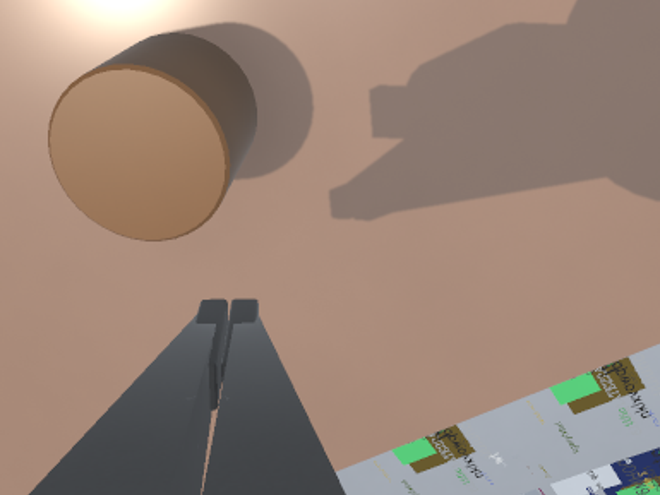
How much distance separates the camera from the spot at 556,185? Roughly 8 inches.
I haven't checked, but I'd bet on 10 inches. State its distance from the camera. That's 8 inches.
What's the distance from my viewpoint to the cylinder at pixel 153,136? Close to 6.3 inches.
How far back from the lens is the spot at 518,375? The depth is 9.4 inches.
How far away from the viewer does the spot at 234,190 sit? Around 8.3 inches.
